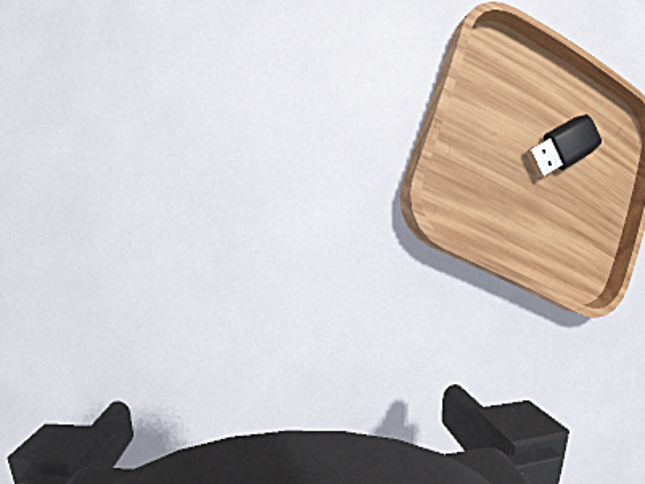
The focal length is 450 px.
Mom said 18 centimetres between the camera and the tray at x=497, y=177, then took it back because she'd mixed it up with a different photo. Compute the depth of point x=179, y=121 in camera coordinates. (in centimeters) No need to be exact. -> 16 centimetres
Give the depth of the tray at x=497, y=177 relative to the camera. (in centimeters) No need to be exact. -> 17 centimetres
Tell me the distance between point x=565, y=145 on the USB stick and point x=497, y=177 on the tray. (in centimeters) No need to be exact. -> 3 centimetres
